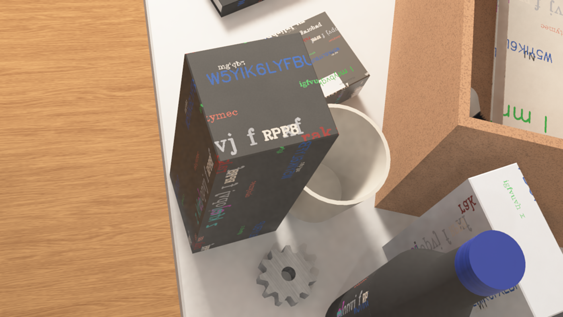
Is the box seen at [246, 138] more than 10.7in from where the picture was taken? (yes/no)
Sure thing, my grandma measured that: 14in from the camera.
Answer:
yes
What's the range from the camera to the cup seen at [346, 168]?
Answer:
It's 21.4in away.
